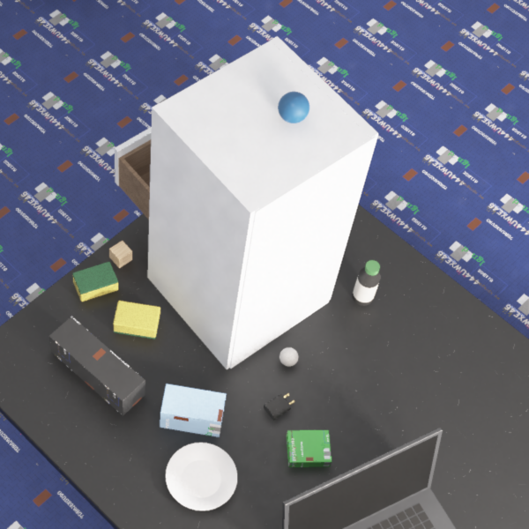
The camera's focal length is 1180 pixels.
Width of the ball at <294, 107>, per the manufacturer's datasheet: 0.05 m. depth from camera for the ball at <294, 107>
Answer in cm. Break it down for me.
Real span ≈ 5.0 cm (your figure)
Opposite edges: (278, 107), (309, 107)
Span in pixels = 309 - 278 = 31 px
Depth = focal length × real span / span in pixels = 1180 × 5.0 / 31 = 190.3 cm
